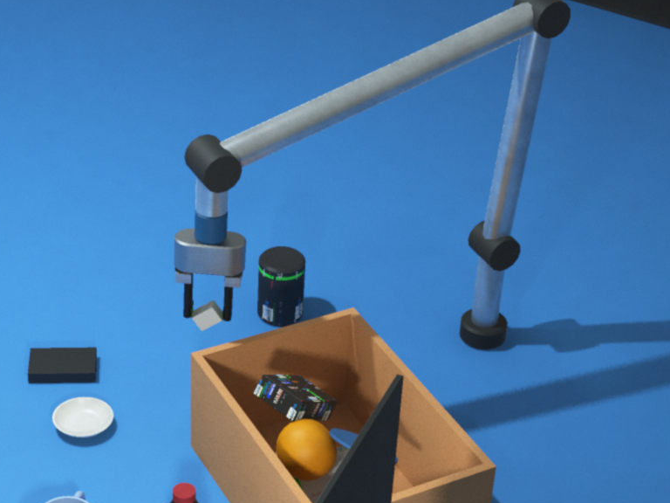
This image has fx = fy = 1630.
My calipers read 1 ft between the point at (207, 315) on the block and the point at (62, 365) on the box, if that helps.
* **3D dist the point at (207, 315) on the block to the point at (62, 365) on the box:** 1 ft
